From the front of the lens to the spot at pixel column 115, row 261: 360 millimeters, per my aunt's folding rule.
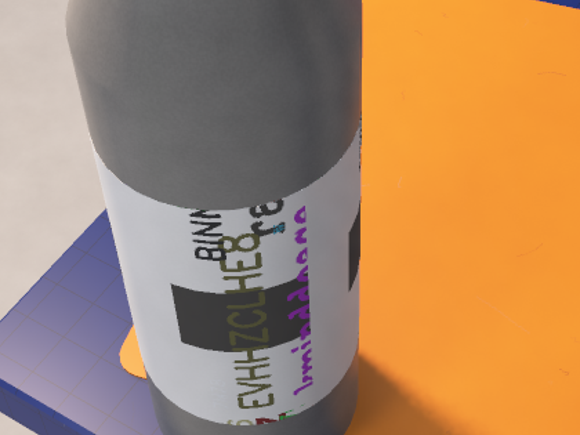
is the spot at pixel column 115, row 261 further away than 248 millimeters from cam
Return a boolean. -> True
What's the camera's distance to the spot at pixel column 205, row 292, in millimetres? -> 250 millimeters
